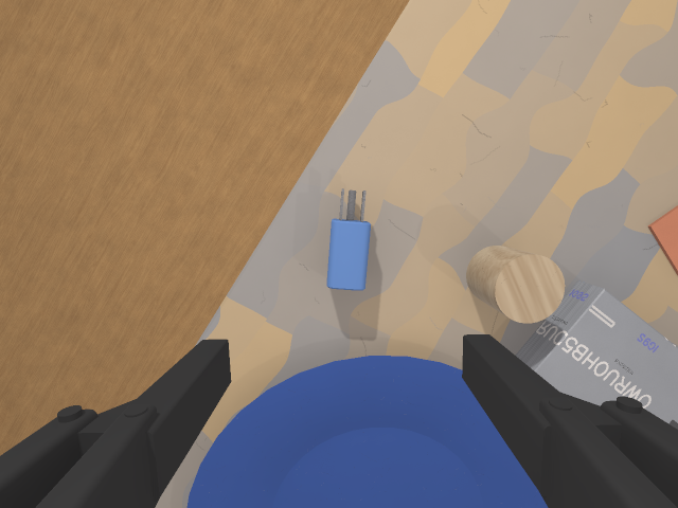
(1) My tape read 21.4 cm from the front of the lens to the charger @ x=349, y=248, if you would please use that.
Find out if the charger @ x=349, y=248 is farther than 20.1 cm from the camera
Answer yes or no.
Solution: Yes.
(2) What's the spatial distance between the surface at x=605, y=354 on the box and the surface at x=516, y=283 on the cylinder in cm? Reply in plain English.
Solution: 8.6 cm
